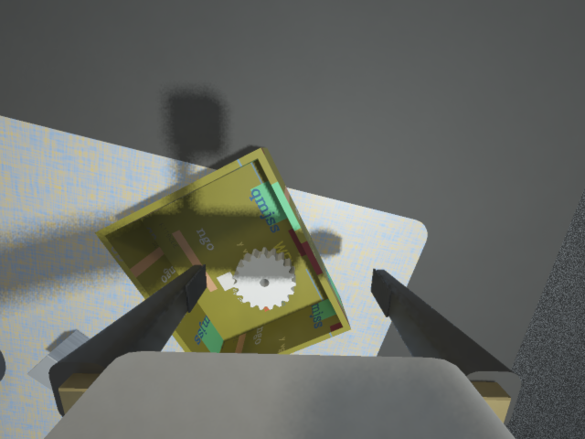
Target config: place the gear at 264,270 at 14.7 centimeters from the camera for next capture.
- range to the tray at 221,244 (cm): 21
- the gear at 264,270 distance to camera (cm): 20.2
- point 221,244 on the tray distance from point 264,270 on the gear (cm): 4.4
